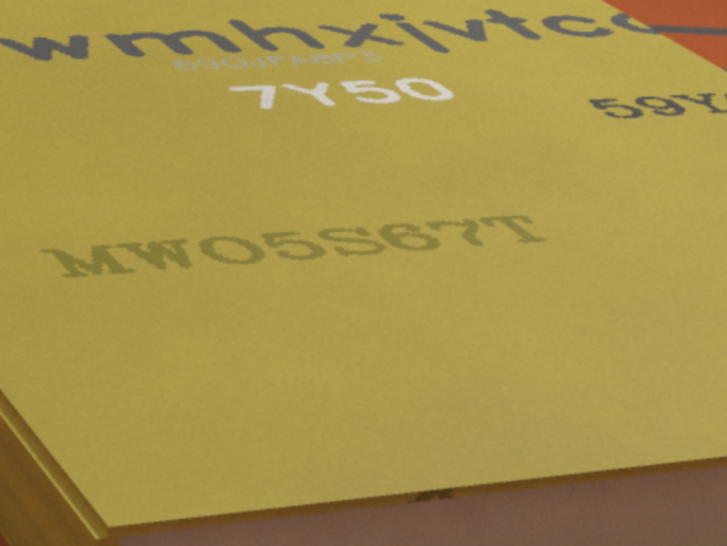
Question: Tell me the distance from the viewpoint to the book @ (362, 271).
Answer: 11.7 inches

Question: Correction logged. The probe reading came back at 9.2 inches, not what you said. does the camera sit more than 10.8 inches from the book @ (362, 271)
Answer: no

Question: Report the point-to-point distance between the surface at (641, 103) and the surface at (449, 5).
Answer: 1.4 inches

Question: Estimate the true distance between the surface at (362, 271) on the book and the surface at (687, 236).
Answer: 1.3 inches

